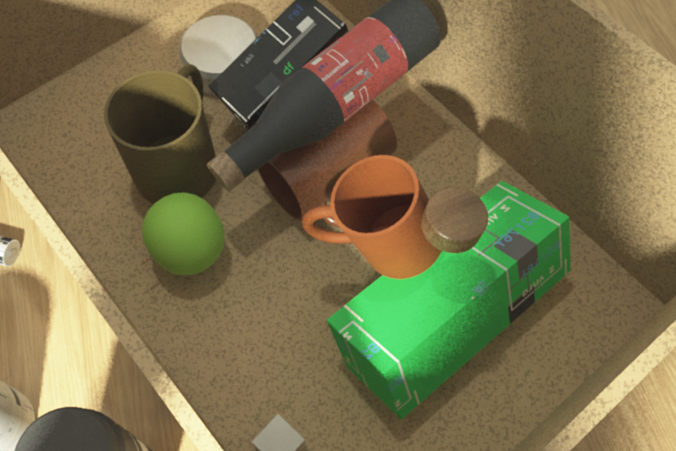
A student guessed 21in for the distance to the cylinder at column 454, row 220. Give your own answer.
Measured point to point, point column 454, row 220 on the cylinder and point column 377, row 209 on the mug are 4in apart.
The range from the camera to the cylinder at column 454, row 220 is 20in.
